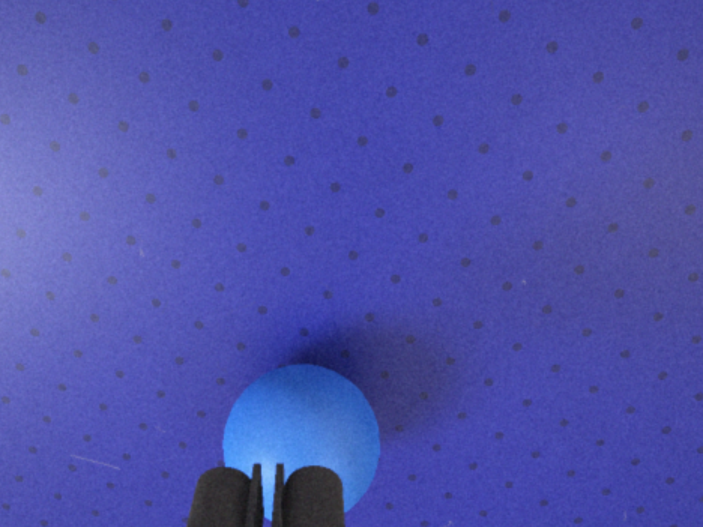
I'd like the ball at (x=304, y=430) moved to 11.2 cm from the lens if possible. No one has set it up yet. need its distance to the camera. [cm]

~14.1 cm

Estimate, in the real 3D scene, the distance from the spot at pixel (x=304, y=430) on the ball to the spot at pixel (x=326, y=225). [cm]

~5.5 cm

